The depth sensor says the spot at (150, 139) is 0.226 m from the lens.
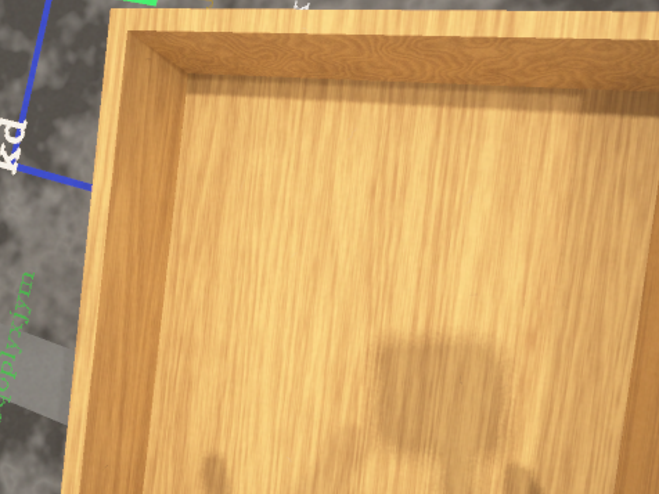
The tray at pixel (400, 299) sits 0.23 m from the camera.
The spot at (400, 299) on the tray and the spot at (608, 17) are 0.12 m apart.
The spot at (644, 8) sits 0.217 m from the camera.
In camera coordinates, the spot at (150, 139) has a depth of 0.226 m.
